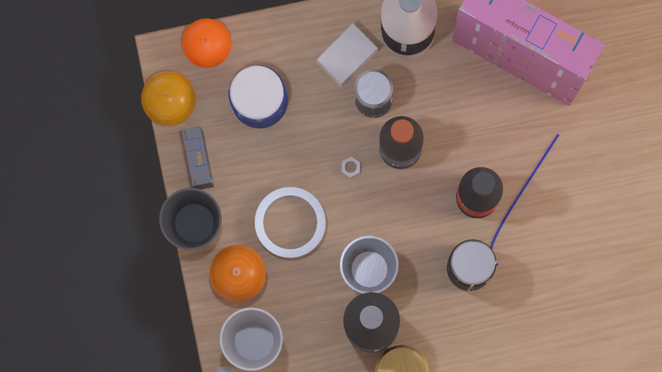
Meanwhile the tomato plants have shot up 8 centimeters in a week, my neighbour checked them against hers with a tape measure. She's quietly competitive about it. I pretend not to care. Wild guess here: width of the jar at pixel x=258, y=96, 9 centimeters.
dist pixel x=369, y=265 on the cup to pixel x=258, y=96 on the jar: 29 centimeters
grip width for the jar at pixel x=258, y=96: 8 centimeters
